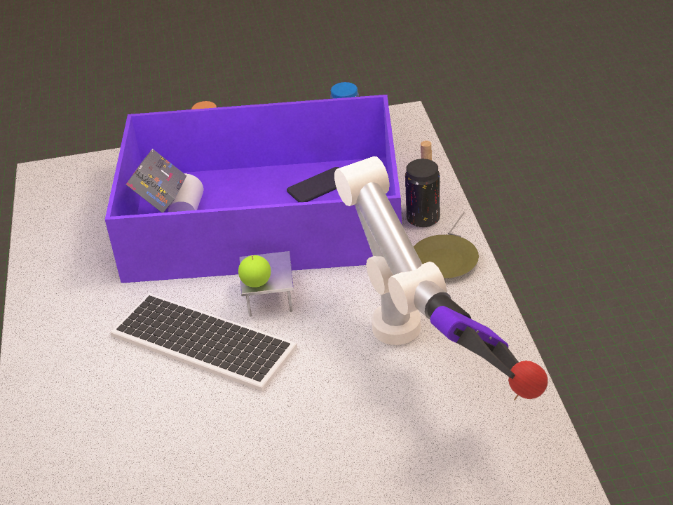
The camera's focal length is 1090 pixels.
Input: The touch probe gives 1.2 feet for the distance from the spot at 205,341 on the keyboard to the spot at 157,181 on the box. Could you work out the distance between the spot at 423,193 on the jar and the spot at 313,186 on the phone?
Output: 1 foot
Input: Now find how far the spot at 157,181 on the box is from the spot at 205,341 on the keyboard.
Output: 1.2 feet
